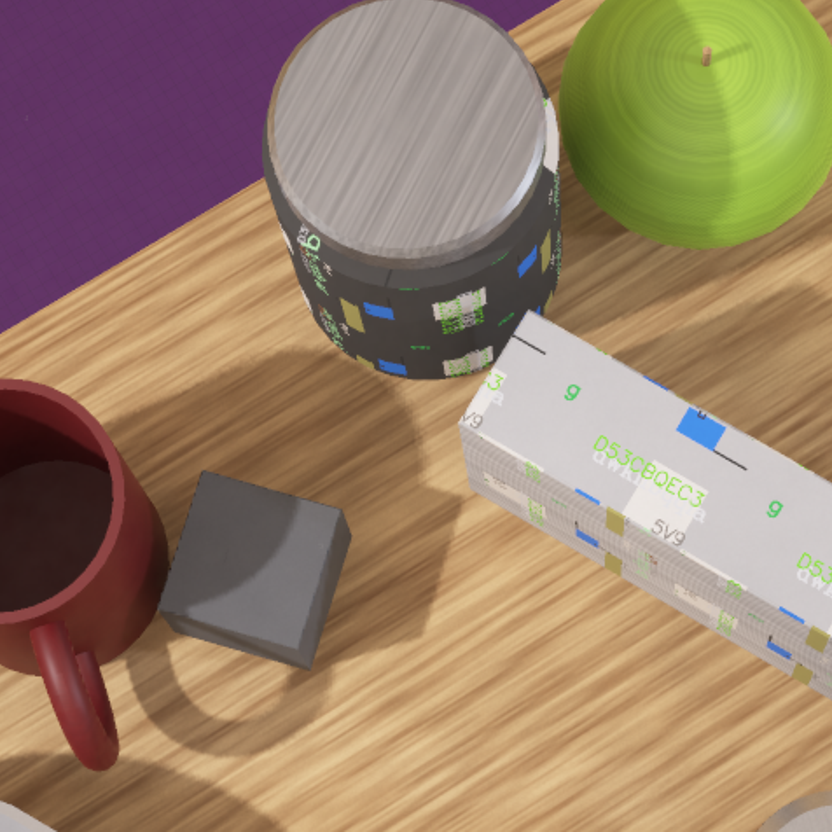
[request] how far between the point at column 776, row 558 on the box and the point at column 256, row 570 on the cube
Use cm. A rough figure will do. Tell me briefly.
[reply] Close to 15 cm.
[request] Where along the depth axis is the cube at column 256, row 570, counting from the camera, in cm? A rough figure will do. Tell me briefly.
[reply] 90 cm.
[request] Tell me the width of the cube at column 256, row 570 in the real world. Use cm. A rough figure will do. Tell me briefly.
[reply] That'd be about 5 cm.
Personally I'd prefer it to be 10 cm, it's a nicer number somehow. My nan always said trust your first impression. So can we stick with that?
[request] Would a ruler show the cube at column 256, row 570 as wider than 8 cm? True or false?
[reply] false
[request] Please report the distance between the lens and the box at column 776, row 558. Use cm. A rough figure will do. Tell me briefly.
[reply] About 85 cm.
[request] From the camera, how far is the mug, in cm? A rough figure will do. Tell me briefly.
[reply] It's about 94 cm away.
